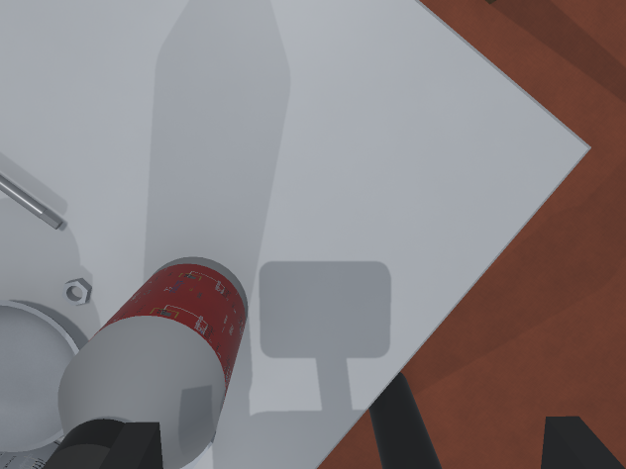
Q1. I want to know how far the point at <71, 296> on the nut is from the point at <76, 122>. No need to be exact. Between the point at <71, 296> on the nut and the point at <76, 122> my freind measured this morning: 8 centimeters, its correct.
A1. It's 8 centimeters, as stated.

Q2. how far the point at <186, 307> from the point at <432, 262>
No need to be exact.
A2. It comes to 12 centimeters.

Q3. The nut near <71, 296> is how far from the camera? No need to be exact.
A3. The depth is 25 centimeters.

